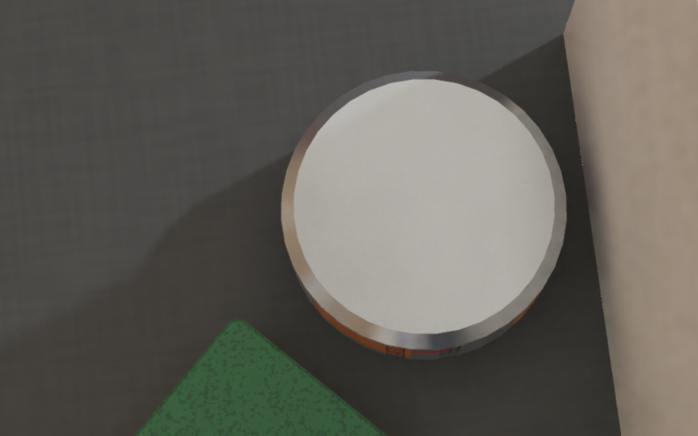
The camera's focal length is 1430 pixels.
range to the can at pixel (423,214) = 0.42 m
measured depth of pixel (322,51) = 0.47 m
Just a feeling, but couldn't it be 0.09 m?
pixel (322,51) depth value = 0.47 m
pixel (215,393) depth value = 0.42 m
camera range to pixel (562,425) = 0.44 m
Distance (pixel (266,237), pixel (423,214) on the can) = 0.06 m
